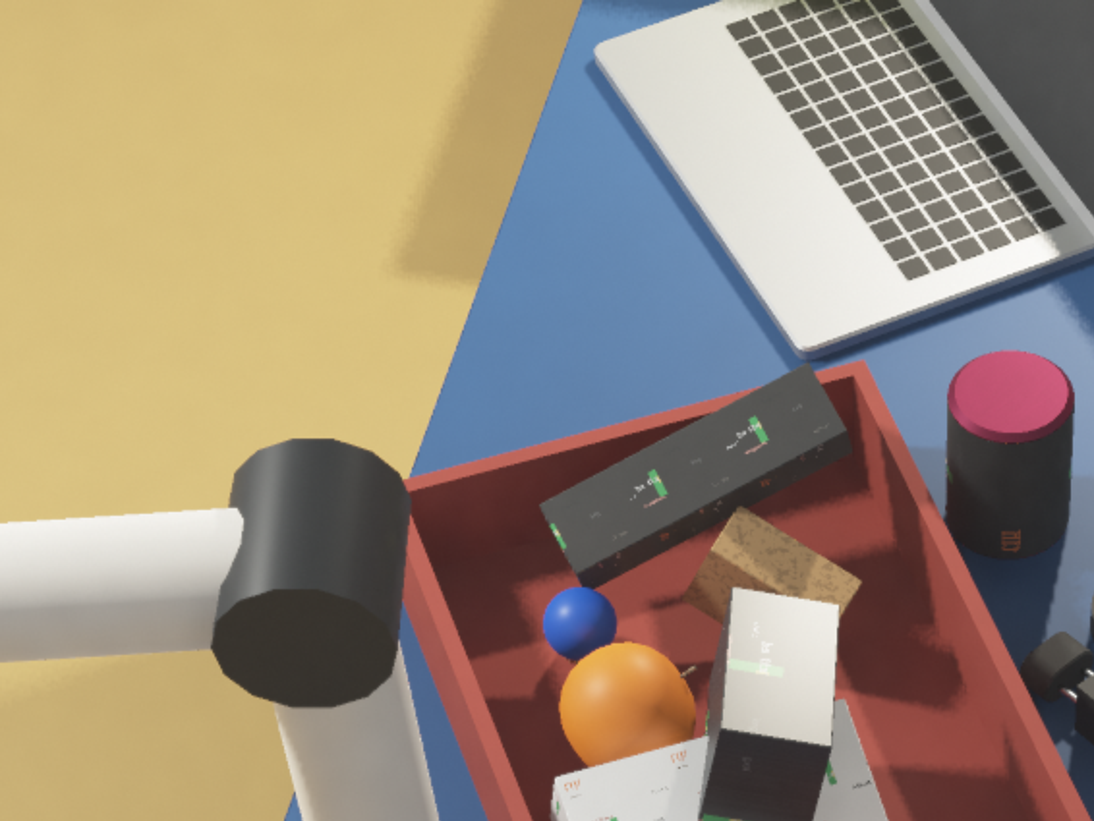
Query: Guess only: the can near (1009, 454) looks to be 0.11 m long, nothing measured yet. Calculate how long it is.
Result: 0.13 m
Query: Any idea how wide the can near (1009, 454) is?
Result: 0.07 m
